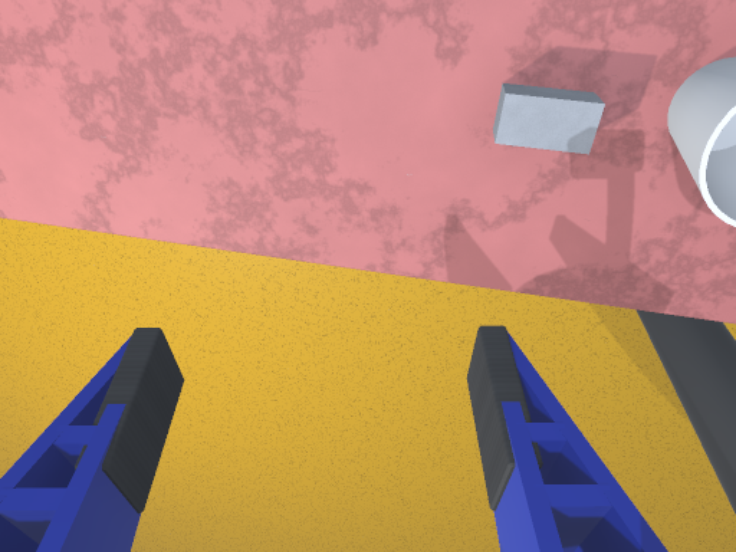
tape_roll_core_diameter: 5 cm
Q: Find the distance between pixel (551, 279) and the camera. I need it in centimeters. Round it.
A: 40
